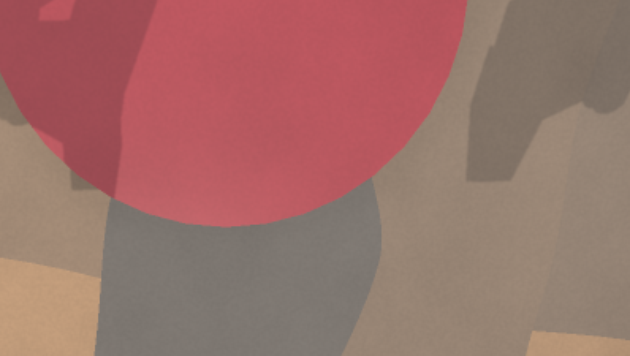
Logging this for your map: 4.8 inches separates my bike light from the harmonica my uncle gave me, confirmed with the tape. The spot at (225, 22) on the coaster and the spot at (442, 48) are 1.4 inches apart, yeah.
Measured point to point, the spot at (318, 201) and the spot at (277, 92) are 0.8 inches apart.
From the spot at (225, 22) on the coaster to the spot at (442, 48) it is 1.4 inches.
